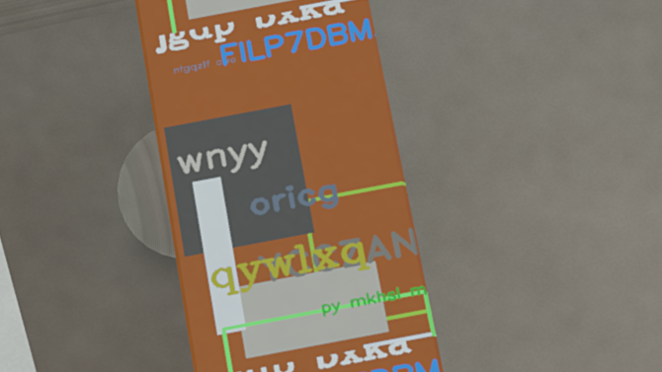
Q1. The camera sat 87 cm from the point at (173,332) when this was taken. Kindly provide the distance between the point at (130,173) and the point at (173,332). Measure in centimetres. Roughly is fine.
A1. 4 cm.

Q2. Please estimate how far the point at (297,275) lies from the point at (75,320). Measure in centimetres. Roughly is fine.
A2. 23 cm.

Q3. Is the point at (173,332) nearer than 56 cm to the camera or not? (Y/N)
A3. N.

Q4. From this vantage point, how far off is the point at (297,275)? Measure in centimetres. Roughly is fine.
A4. 65 cm.

